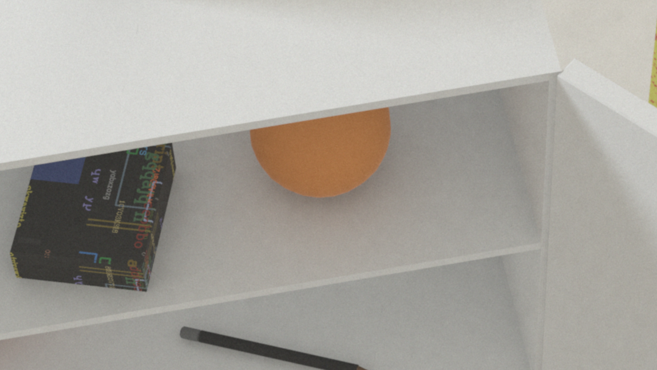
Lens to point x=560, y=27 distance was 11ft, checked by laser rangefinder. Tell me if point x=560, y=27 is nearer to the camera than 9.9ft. no
